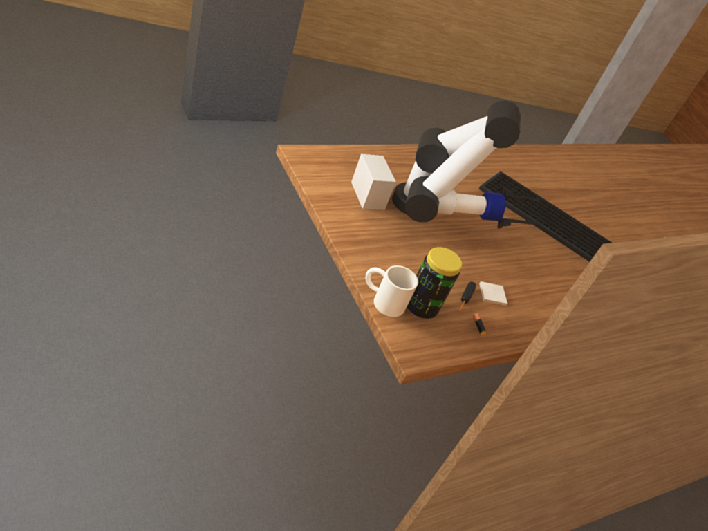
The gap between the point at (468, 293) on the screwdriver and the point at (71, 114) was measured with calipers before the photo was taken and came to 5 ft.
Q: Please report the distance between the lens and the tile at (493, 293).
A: Roughly 3.5 ft.
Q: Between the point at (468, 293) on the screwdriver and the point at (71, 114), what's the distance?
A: 5 ft.
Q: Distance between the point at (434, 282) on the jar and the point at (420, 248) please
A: Roughly 0.6 ft.
